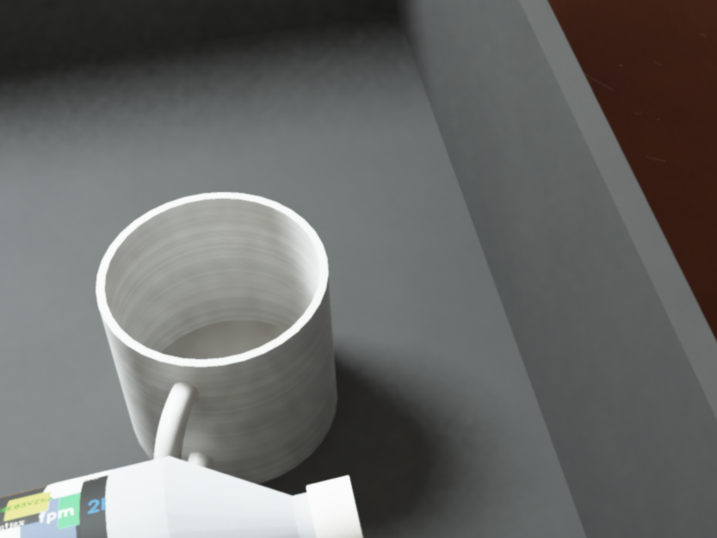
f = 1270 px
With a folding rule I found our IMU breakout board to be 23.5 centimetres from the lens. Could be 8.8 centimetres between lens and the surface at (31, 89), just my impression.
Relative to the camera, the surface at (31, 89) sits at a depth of 71 centimetres.
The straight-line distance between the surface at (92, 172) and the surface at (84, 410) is 15.2 centimetres.
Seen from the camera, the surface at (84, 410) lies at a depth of 56.3 centimetres.
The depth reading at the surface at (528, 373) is 56.7 centimetres.
